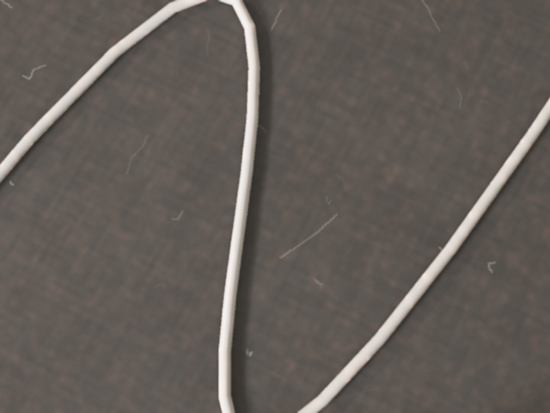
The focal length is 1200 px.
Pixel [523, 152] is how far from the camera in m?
0.461 m

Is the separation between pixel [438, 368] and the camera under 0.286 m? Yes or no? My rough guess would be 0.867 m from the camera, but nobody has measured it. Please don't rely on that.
no

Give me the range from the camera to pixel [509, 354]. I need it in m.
0.438 m

